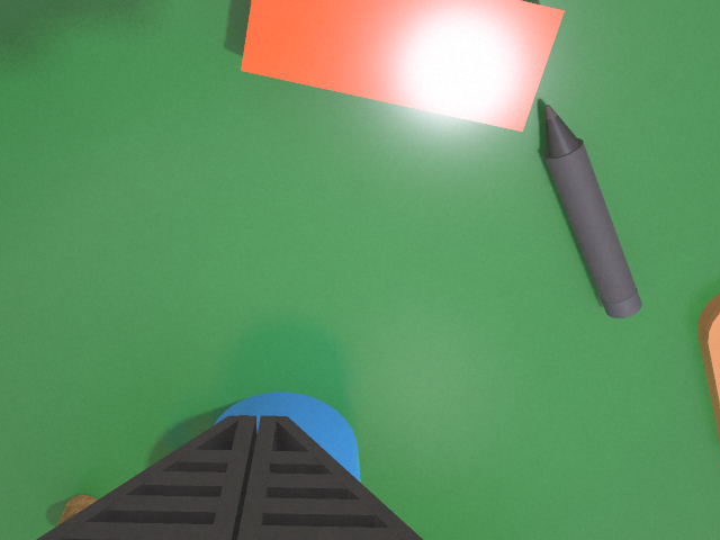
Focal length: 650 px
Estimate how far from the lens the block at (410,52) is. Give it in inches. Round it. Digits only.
10
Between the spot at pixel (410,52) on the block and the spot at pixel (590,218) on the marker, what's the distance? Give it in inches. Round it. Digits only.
5
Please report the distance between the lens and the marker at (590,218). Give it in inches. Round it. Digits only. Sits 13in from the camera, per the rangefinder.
13
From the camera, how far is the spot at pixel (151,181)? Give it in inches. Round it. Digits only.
13
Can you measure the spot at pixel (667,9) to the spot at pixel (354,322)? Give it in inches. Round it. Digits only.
8
